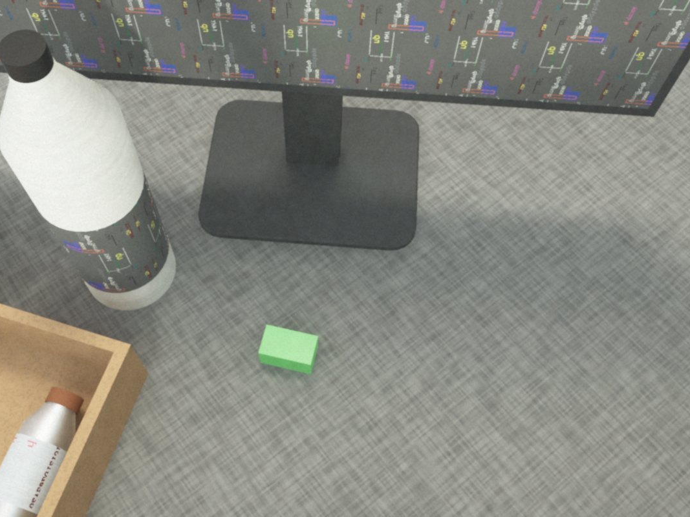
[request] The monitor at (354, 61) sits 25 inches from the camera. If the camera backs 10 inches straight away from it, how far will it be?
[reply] 35 inches
